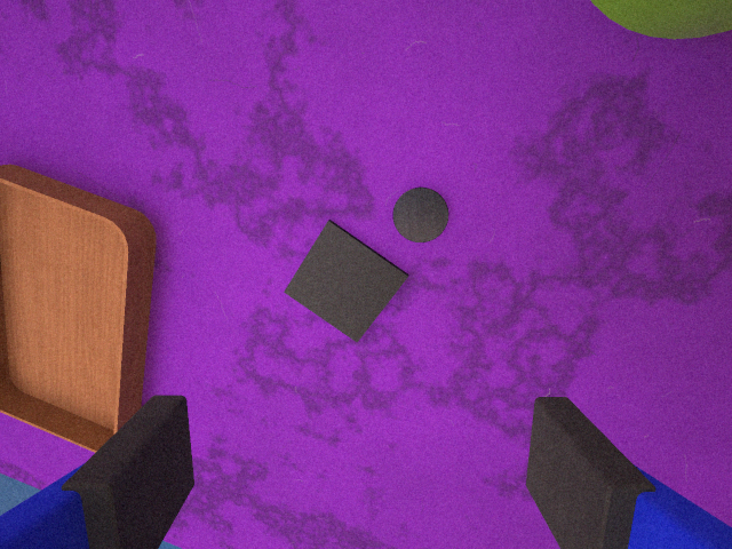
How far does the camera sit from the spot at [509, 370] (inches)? 7.9
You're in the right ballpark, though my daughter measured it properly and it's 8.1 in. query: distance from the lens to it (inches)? 8.1
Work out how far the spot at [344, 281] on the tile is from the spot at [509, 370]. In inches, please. 3.8
